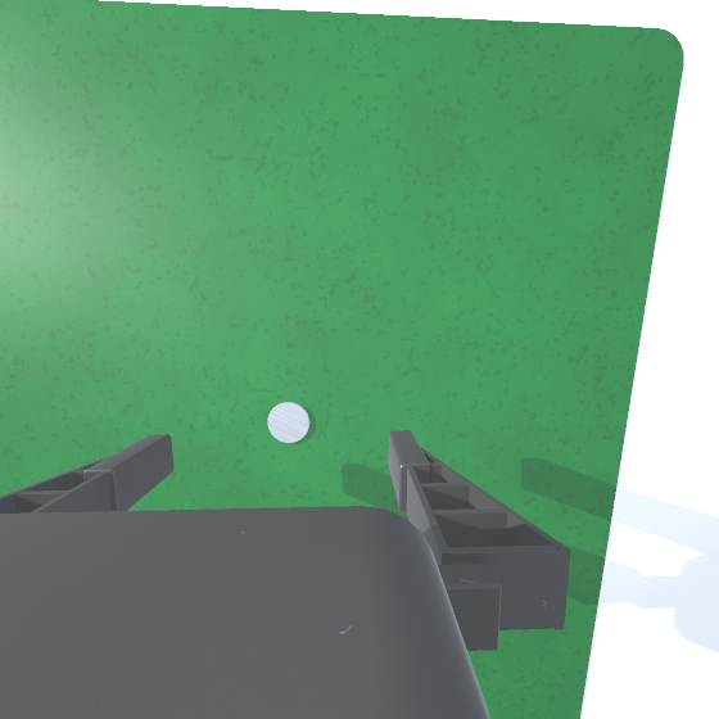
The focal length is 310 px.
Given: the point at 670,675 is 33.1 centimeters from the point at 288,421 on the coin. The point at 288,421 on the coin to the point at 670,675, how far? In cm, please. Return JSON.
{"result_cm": 33.1}

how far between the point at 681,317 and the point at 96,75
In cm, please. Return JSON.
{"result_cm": 38.2}

